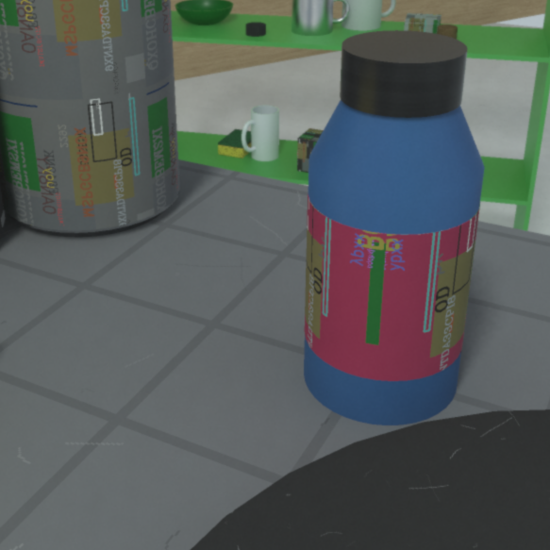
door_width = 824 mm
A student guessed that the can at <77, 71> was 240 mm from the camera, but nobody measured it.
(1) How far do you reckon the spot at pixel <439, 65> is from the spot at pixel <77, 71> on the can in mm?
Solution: 146
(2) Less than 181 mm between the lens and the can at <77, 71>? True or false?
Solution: false
